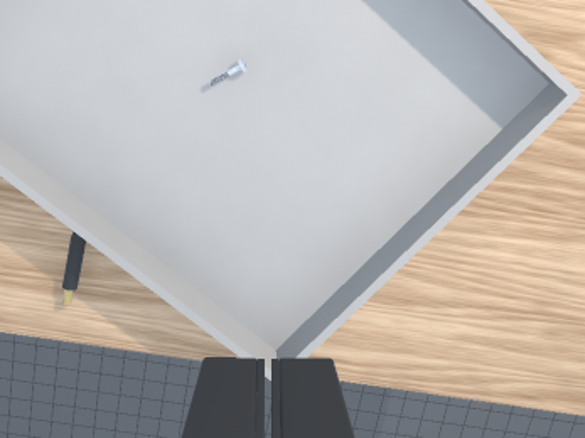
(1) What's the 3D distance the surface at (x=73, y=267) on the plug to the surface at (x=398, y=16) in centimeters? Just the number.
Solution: 22.2
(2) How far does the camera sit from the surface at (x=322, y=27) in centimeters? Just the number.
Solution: 39
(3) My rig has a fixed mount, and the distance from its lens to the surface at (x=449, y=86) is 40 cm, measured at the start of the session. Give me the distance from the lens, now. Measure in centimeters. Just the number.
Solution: 40
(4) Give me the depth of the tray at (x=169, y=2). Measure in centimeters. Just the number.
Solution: 37.6
